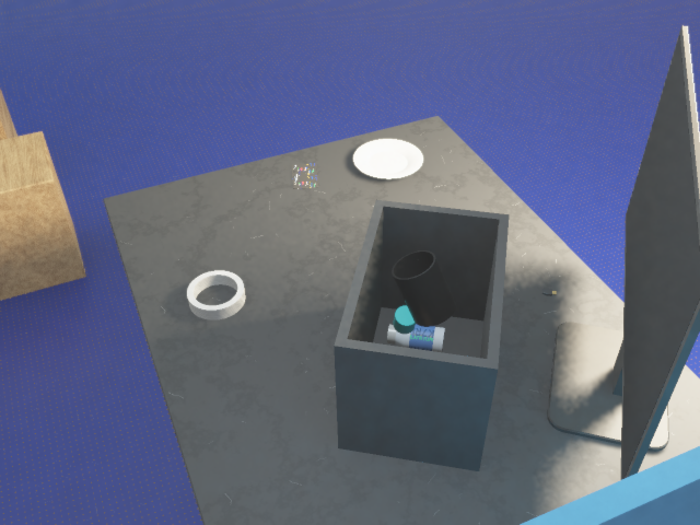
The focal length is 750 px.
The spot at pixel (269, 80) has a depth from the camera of 131.4 inches.
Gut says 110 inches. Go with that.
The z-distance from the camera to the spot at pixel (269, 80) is 131.4 inches.
